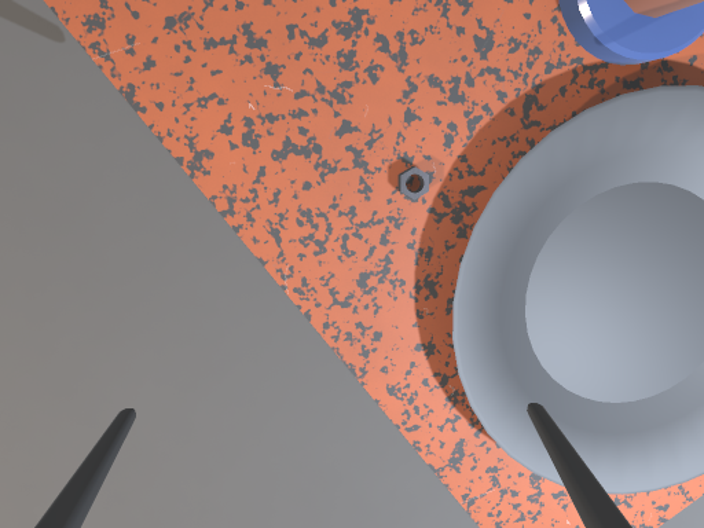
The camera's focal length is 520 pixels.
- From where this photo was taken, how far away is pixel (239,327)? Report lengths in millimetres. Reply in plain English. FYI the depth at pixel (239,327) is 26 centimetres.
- The depth of pixel (239,327) is 260 mm.
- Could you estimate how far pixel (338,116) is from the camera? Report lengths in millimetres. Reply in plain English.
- Pixel (338,116) has a depth from the camera of 244 mm.
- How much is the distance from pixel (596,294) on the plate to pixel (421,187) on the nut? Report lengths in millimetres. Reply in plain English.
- The Euclidean distance from pixel (596,294) on the plate to pixel (421,187) on the nut measures 112 mm.
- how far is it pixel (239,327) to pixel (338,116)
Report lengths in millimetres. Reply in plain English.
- Between pixel (239,327) and pixel (338,116), the distance is 114 mm.
